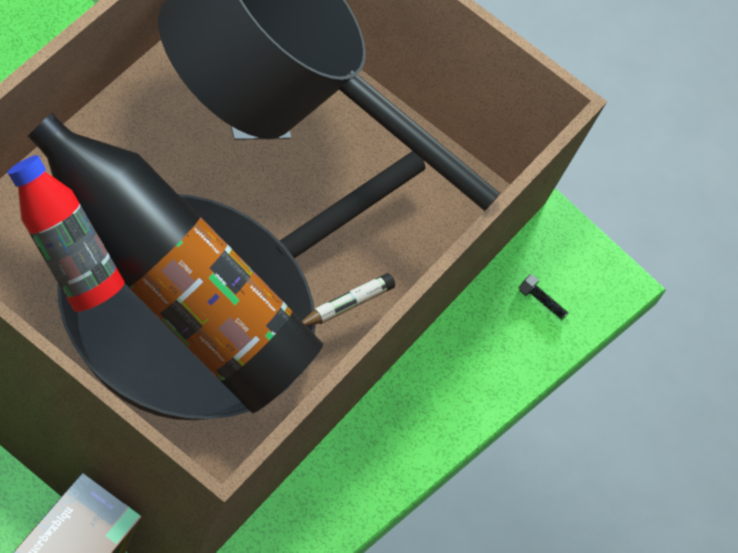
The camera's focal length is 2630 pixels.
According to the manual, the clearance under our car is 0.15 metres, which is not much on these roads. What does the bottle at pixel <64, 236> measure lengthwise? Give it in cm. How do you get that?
Distance from the camera ≈ 222.4 cm
Edge pixels: (21, 161), (101, 301)
Span in pixels = √((101 - 21)² + (301 - 161)²) = 161 px
Real span = distance from the camera × span in pixels / focal length = 222.4 × 161 / 2630 = 13.6 cm
